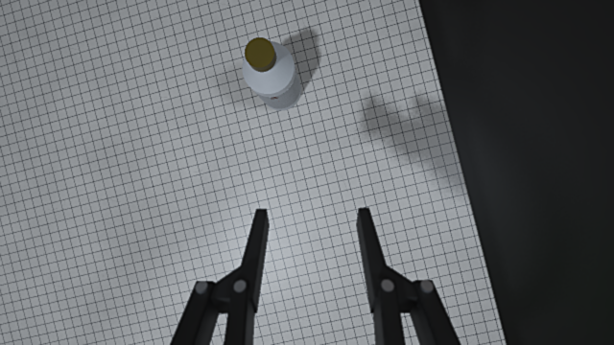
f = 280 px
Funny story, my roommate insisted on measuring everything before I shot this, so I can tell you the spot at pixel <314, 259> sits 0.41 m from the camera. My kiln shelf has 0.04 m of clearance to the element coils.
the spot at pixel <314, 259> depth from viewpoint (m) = 0.41
